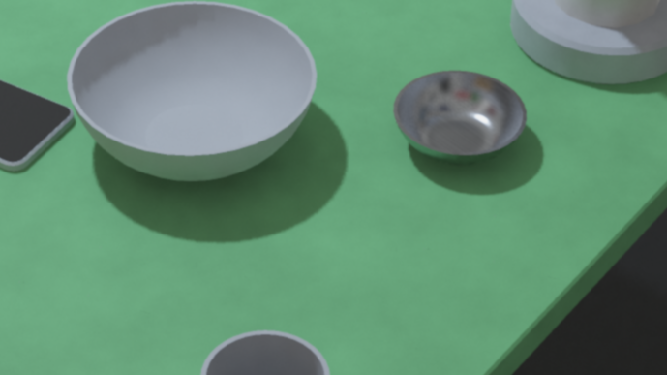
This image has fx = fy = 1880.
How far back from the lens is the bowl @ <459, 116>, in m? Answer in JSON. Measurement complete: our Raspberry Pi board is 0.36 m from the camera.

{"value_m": 1.39}

